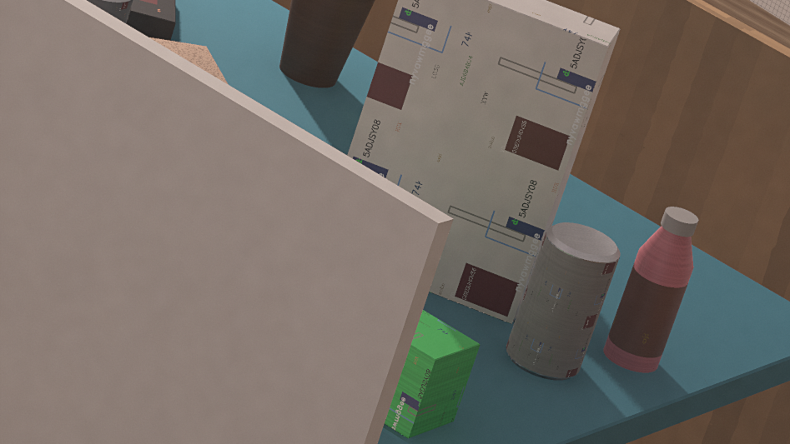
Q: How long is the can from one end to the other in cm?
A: close to 13cm
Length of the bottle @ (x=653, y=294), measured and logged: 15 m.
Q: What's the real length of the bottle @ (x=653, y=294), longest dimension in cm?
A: That 15 m doesn't fit this picture. I'd estimate 15cm.
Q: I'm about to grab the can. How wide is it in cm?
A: I'd estimate 7cm.
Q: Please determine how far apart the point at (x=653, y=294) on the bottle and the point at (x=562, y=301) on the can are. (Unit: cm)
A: 11cm or so.
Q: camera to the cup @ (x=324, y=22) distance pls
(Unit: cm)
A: I'd estimate 446cm.
